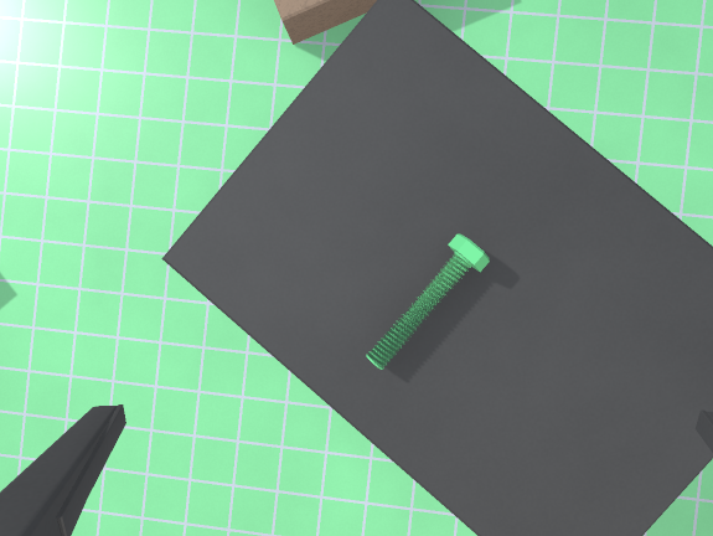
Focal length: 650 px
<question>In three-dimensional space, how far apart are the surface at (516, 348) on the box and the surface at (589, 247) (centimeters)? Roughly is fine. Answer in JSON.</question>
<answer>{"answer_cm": 3}</answer>
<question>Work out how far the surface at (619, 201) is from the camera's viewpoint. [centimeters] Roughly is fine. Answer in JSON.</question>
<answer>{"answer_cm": 17}</answer>
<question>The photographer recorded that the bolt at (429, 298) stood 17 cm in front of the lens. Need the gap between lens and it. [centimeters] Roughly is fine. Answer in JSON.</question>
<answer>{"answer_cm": 17}</answer>
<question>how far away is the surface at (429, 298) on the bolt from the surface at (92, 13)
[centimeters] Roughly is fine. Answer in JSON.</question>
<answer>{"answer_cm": 21}</answer>
